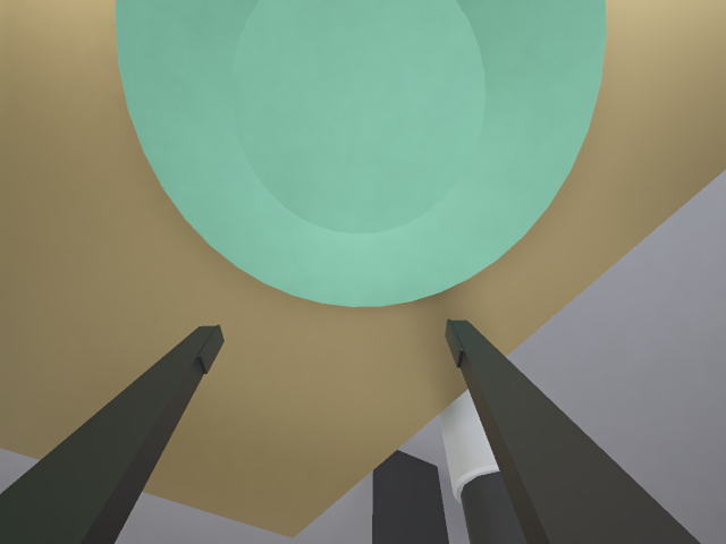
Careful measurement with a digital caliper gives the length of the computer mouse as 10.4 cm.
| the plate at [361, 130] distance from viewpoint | 17.8 cm. |
